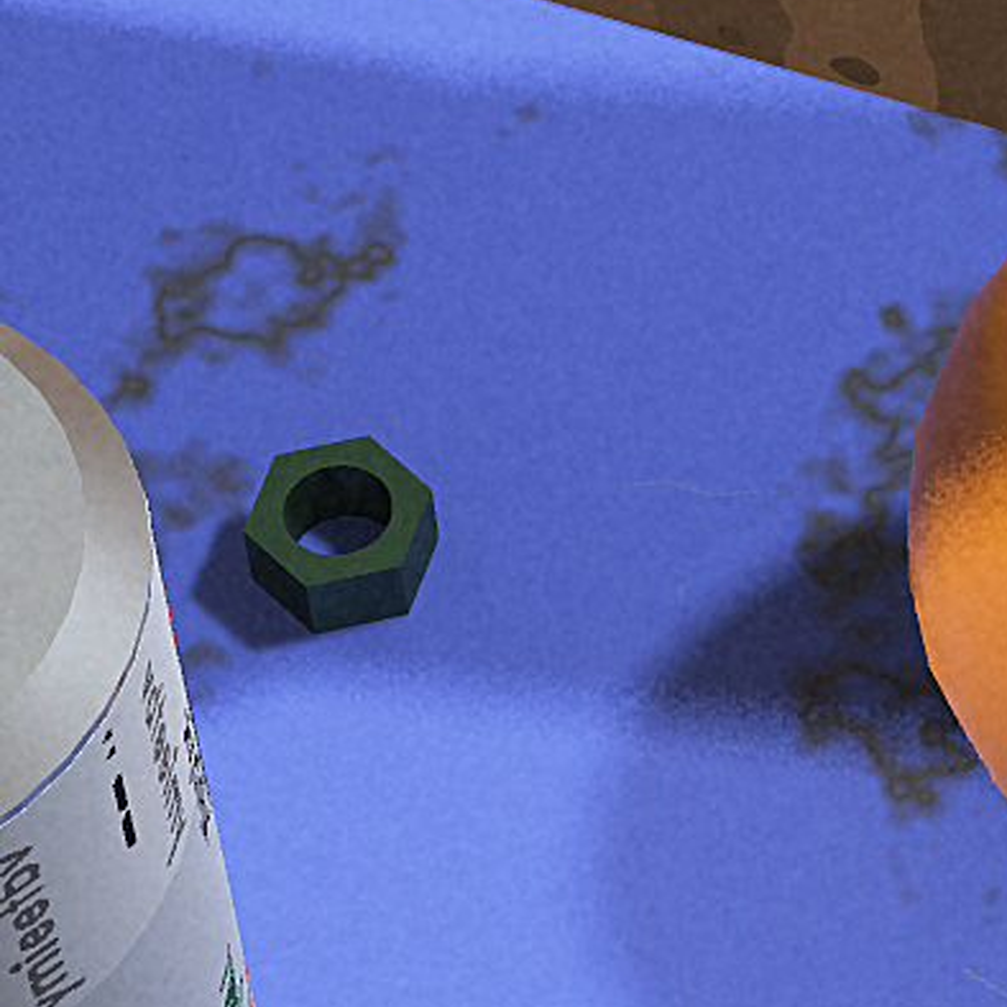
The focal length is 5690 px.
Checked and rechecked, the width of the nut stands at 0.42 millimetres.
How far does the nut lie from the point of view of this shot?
~554 millimetres

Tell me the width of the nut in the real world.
Roughly 18 millimetres. The 0.42 millimetres figure must have the wrong number or unit.

